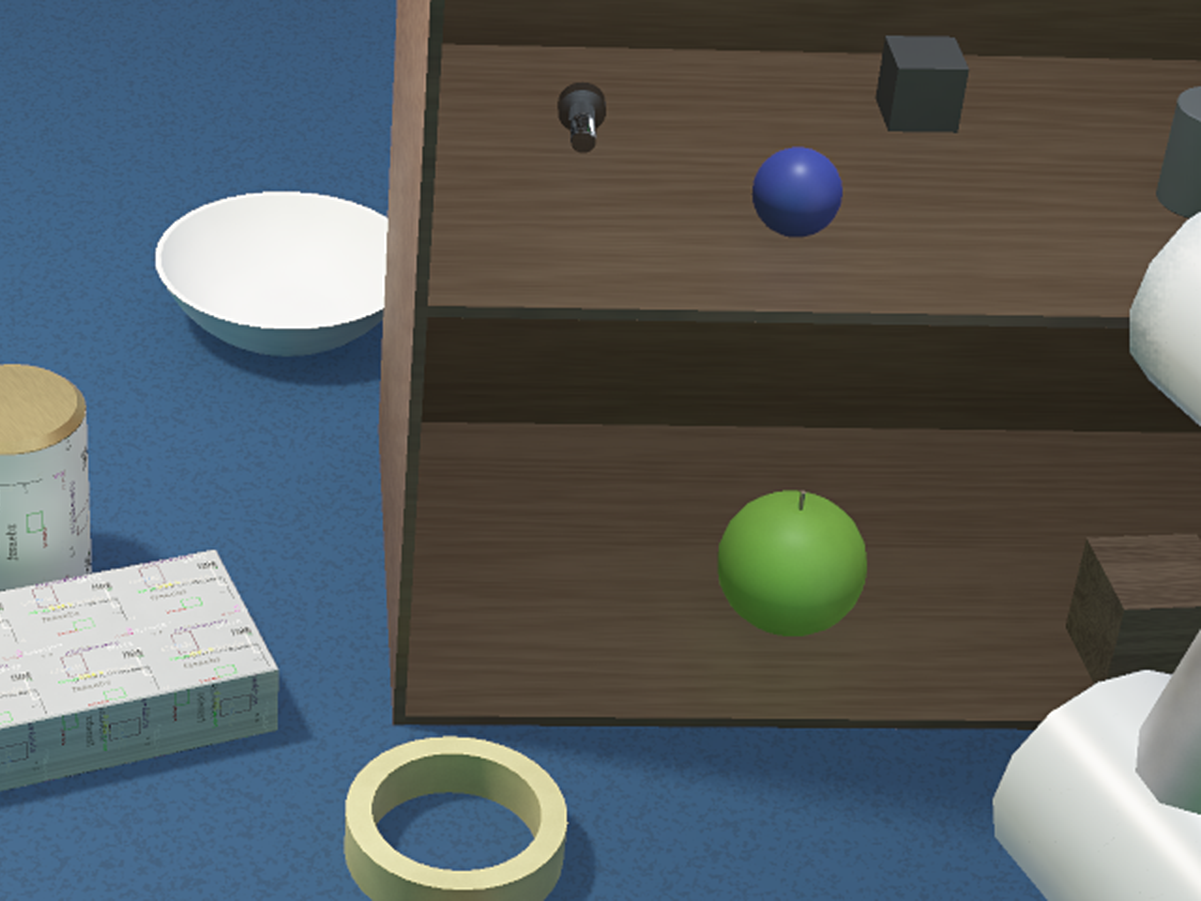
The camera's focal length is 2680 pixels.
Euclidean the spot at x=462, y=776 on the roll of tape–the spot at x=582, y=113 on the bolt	31.2cm
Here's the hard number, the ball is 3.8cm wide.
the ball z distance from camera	115.8cm
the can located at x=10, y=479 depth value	125.4cm
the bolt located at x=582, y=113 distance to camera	123.5cm
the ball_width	3.8cm
